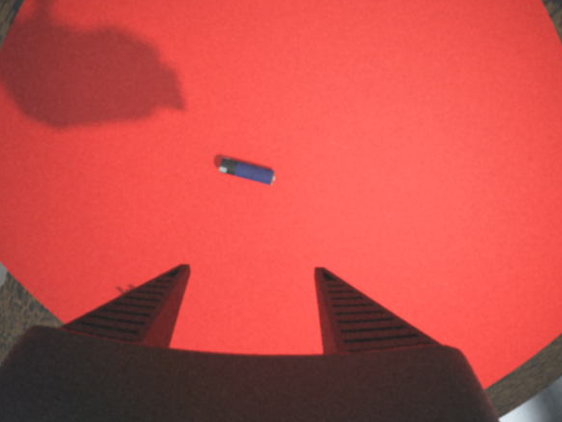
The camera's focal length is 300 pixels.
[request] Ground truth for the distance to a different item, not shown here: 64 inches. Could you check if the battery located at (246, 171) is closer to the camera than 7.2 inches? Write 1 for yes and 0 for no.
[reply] 0
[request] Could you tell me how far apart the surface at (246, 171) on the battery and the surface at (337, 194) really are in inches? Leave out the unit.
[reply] 3.6
